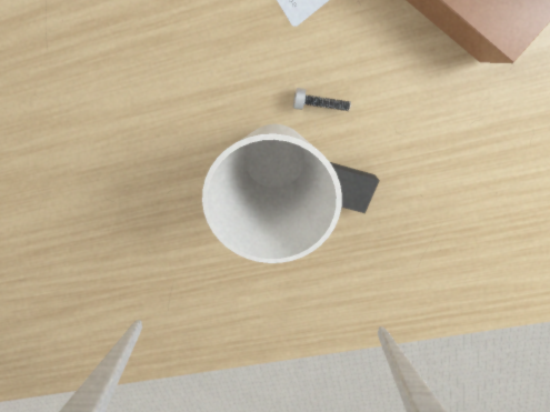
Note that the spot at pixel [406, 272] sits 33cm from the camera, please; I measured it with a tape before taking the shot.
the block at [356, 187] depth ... 28cm
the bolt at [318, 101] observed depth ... 26cm
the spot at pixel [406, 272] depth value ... 33cm
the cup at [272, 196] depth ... 28cm
